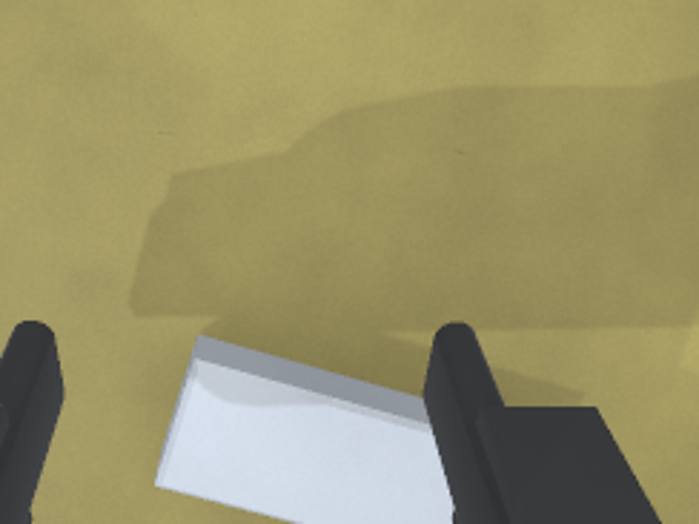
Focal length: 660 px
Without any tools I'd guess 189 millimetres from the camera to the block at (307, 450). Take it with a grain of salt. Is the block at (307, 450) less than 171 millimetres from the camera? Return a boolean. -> True
